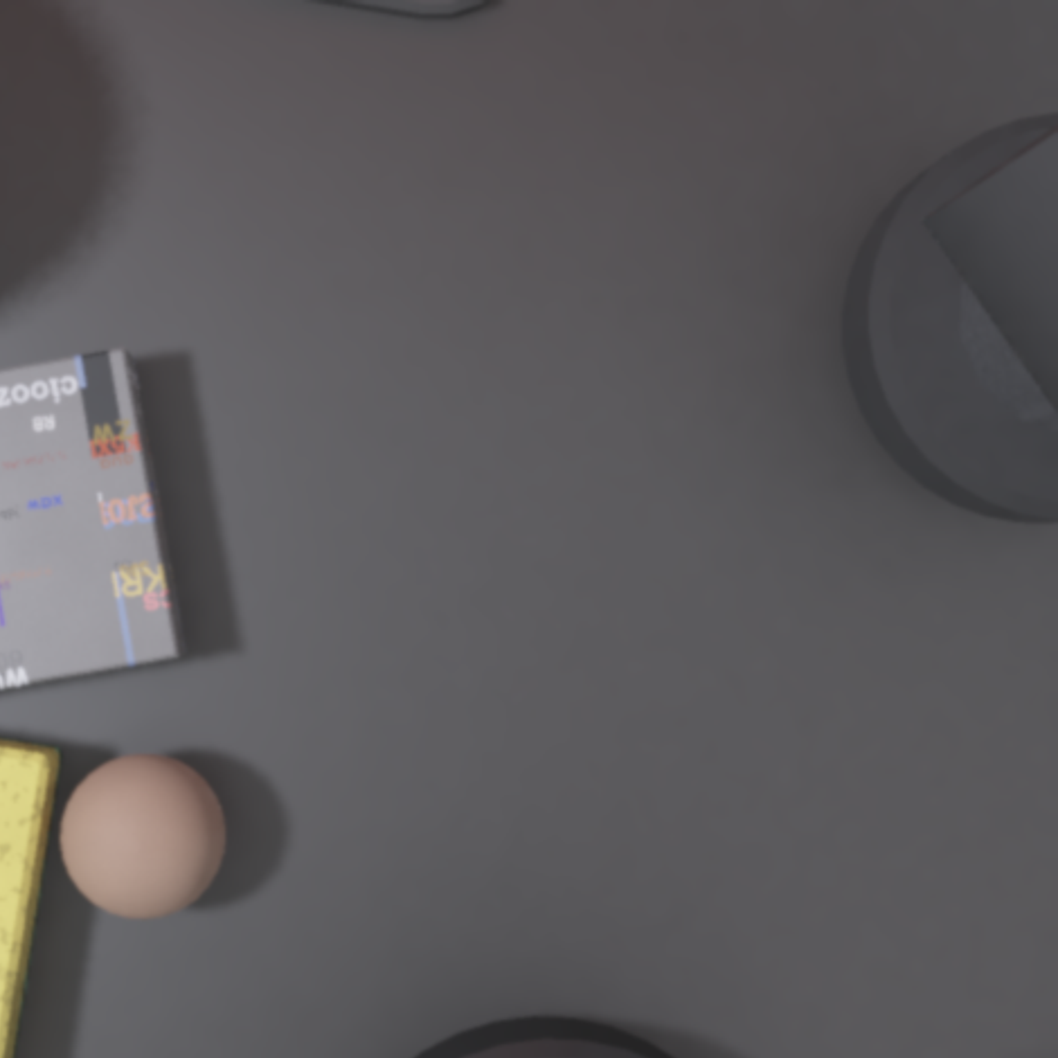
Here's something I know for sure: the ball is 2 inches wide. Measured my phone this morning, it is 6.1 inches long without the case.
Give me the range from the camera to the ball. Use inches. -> 25.7 inches
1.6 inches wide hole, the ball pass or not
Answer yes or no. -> No
